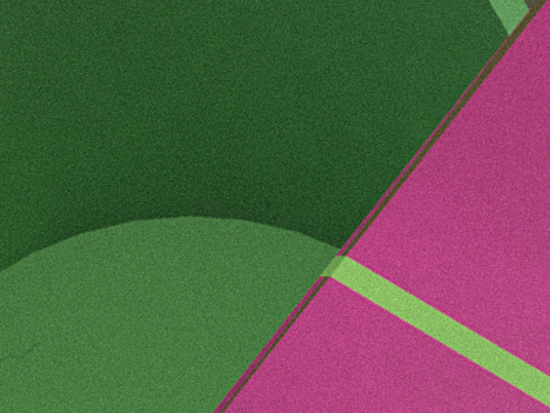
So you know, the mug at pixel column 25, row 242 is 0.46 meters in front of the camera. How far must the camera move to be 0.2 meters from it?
0.26 meters
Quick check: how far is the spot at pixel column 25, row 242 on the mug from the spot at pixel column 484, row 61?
0.081 meters
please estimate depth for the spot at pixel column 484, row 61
0.398 meters
